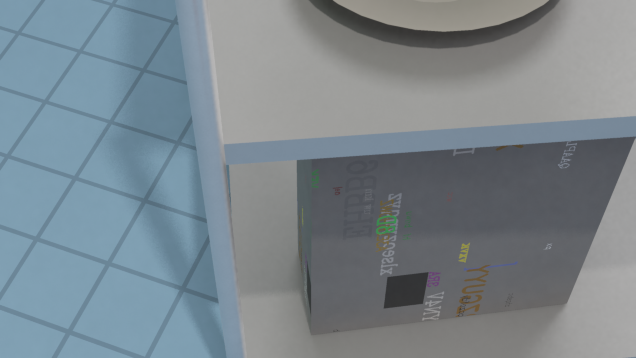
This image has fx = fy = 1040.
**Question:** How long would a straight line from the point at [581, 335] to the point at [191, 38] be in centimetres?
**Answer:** About 38.8 cm

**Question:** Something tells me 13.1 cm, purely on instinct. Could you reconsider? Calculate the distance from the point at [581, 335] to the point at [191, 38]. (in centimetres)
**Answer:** About 38.8 cm

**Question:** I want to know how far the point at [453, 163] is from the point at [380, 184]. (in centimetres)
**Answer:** About 3.9 cm

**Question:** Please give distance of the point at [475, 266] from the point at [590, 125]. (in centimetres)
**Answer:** About 18.5 cm

